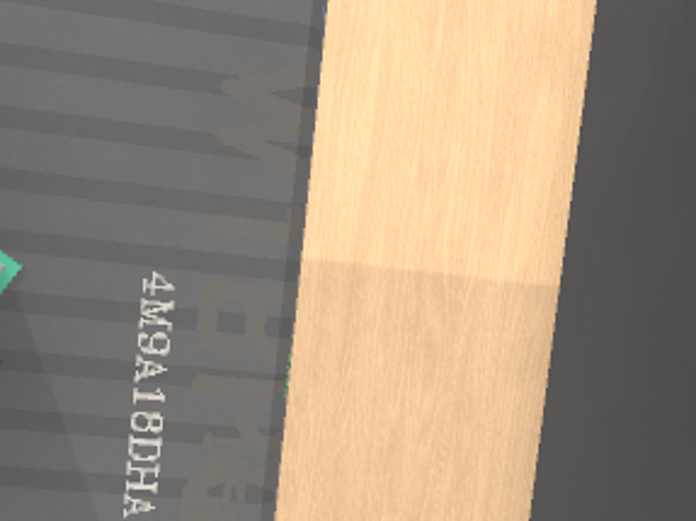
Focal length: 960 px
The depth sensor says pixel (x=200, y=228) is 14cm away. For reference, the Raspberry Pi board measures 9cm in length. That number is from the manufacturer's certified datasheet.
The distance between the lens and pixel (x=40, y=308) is 14cm.
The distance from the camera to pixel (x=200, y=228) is 14cm.
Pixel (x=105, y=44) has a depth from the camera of 14cm.
